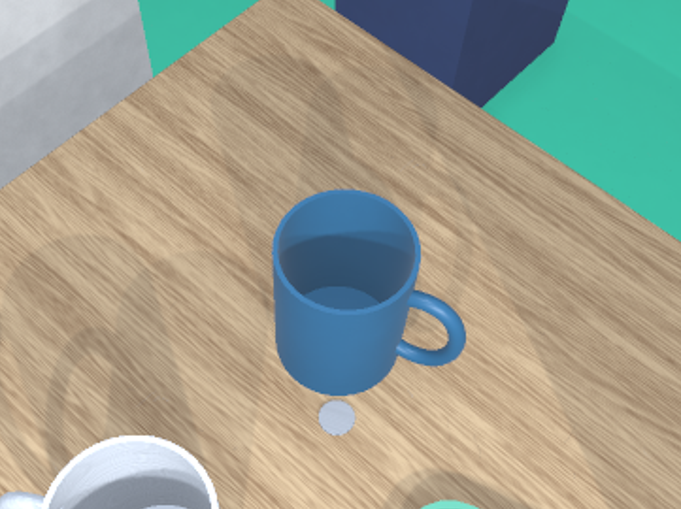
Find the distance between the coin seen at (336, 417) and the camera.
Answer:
roughly 52.9 cm
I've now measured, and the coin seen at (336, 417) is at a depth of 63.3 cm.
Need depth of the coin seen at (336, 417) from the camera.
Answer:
63.3 cm
